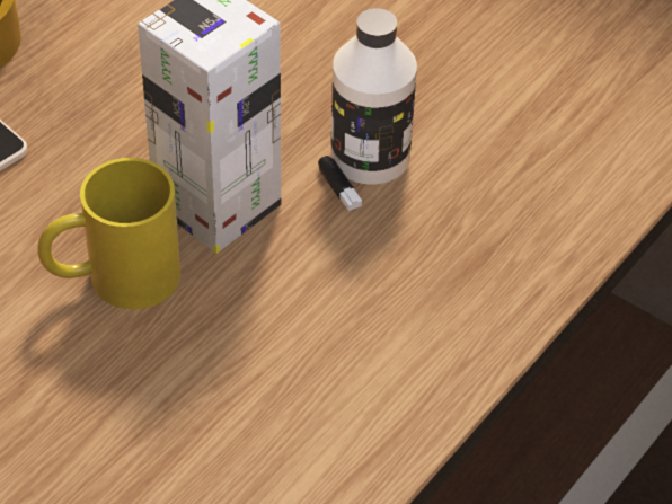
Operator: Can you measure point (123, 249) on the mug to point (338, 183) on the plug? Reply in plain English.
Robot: Roughly 0.7 feet.
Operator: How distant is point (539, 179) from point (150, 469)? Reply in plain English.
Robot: About 1.3 feet.
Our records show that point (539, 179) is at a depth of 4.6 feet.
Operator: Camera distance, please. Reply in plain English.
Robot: It's 4.6 feet away.
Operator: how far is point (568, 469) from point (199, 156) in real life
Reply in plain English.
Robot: 3.1 feet
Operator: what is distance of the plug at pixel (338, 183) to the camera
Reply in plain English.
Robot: 4.5 feet.
